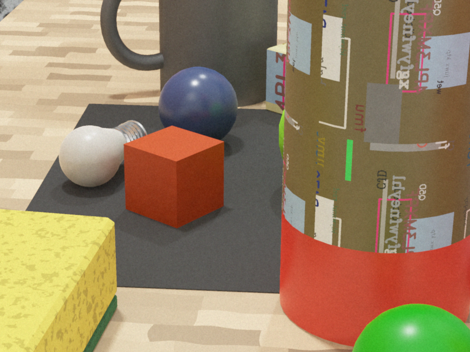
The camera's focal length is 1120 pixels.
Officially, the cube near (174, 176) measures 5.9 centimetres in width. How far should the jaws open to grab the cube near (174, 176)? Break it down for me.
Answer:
Physical span = 5.9 cm (from the question)
So the width is 5.9 cm.
